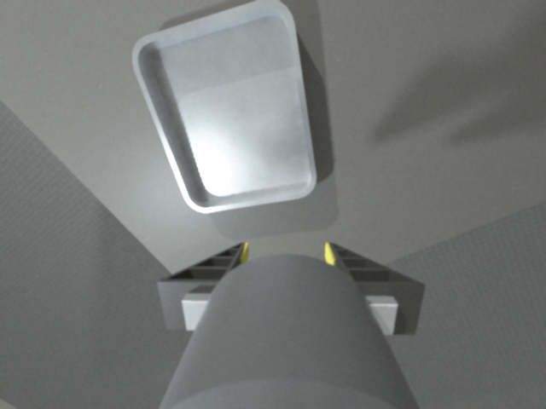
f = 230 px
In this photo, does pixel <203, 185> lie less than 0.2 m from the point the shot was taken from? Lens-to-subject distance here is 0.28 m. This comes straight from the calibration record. nope
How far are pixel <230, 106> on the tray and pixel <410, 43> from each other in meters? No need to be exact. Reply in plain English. From pixel <230, 106> on the tray to pixel <410, 43> it is 0.17 m.
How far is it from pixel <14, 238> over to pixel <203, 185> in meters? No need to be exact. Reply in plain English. The vector from pixel <14, 238> to pixel <203, 185> has a length of 2.22 m.
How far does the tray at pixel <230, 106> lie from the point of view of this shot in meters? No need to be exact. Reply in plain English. The camera sees the tray at pixel <230, 106> at a depth of 0.24 m.
